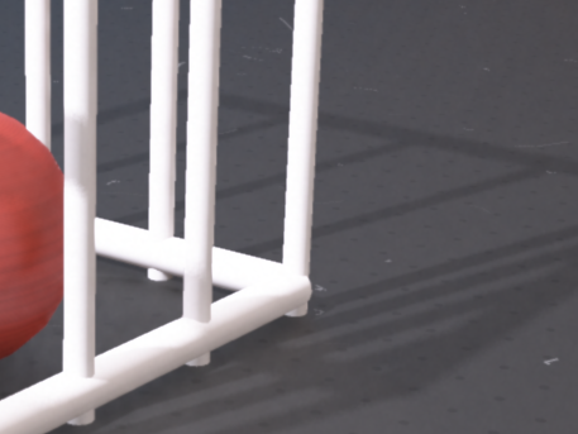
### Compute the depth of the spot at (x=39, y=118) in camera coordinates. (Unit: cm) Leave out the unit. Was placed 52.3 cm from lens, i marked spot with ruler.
52.3

